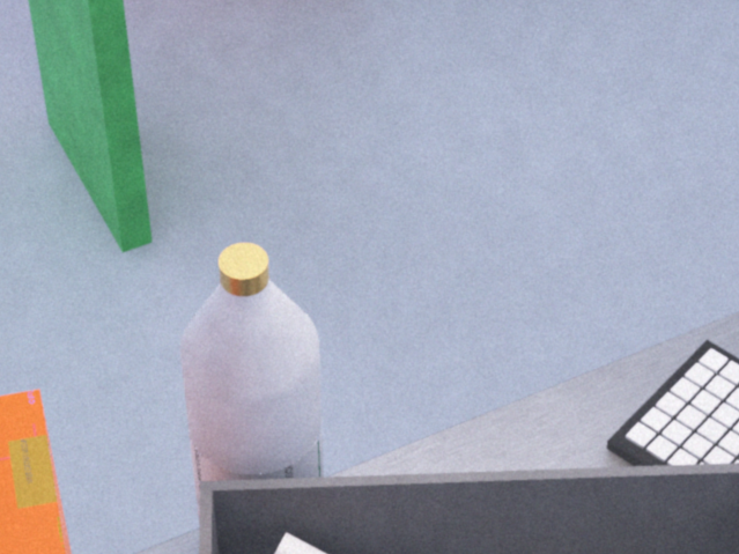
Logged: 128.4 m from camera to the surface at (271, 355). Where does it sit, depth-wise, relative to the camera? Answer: I think there's been a mix-up: it looks like 128.4 centimeters, not 128.4 m.
